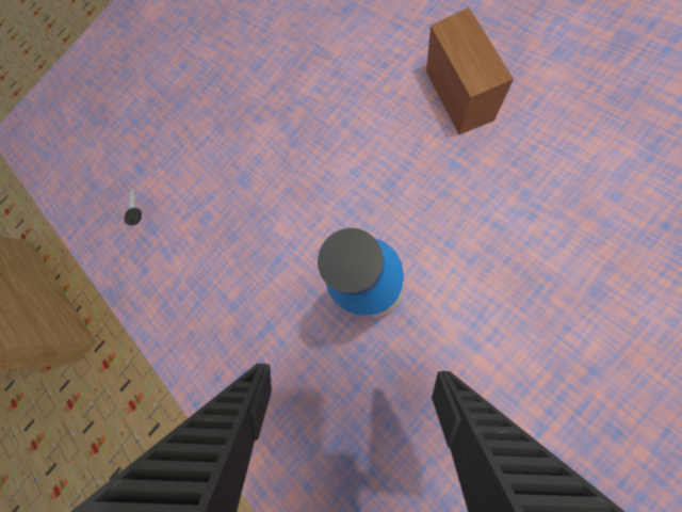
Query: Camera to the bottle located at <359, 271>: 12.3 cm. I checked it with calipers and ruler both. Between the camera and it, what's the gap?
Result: 12.3 cm
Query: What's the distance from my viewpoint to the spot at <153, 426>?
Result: approx. 92.8 cm
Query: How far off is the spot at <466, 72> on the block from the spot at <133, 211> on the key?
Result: approx. 39 cm
